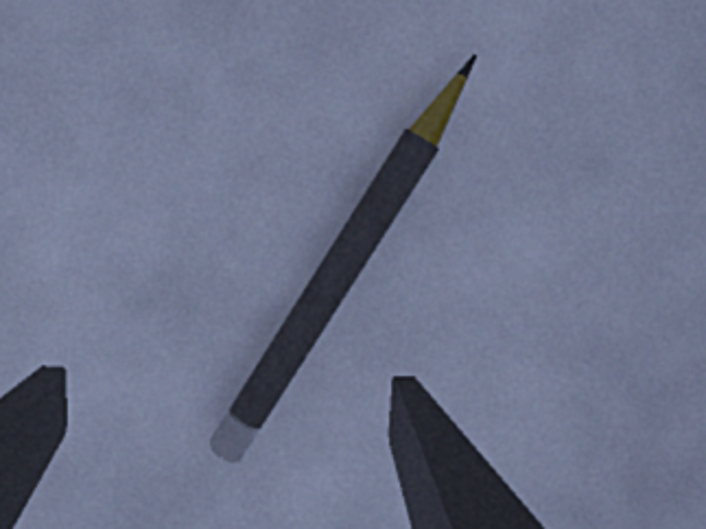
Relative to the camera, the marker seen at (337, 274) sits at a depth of 0.193 m.
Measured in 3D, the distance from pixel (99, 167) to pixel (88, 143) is 0.007 m.
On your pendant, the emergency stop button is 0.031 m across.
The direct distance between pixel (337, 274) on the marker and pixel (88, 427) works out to 0.091 m.
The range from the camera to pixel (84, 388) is 0.204 m.
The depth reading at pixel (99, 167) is 0.187 m.
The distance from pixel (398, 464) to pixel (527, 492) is 0.123 m.
